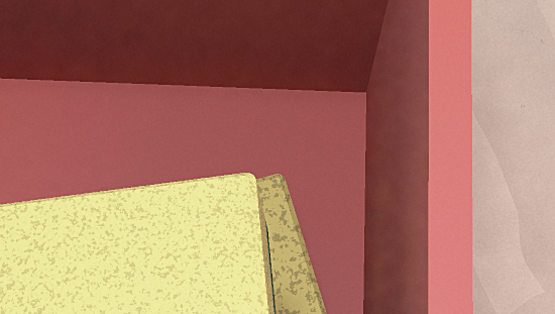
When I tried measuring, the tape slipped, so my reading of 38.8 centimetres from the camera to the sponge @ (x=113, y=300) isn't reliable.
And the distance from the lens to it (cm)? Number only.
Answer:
50.5
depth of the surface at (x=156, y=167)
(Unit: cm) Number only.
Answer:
70.5
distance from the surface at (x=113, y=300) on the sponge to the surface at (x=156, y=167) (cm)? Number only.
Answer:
20.3
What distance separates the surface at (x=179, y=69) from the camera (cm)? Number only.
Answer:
69.8
